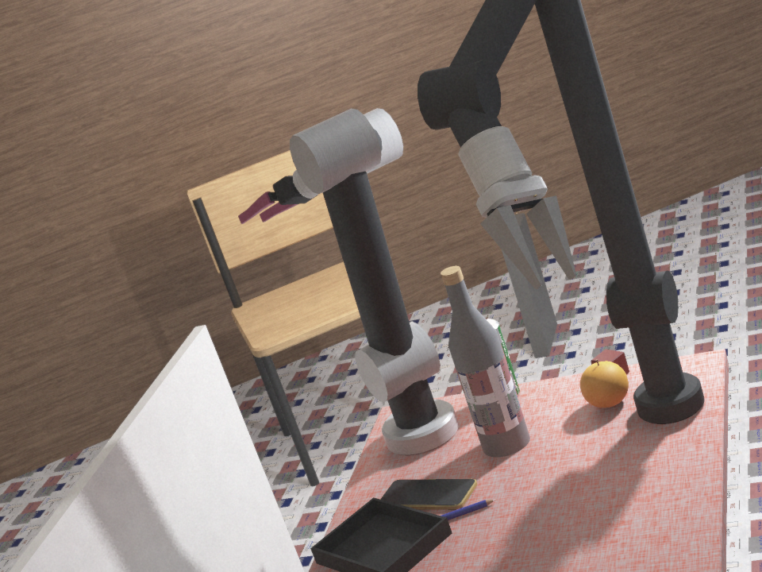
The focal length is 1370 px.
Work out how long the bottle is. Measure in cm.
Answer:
31 cm
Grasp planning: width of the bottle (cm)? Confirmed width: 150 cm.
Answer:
150 cm can't be right. It looks like about 8 cm.
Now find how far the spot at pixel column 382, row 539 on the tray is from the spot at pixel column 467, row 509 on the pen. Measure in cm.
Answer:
13 cm
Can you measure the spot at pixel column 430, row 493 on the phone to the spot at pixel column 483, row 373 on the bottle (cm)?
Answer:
20 cm
